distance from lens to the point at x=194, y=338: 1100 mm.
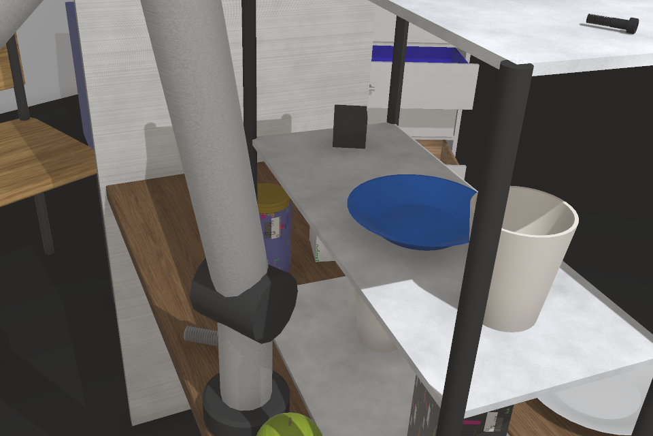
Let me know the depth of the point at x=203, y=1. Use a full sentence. The distance between the lens and the point at x=203, y=1 is 609 mm.
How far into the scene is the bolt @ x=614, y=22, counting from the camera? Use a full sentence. The depth at the bolt @ x=614, y=22 is 514 mm.
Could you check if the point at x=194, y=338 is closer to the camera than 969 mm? No
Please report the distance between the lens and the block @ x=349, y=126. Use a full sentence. In camera coordinates, the block @ x=349, y=126 has a depth of 1044 mm.
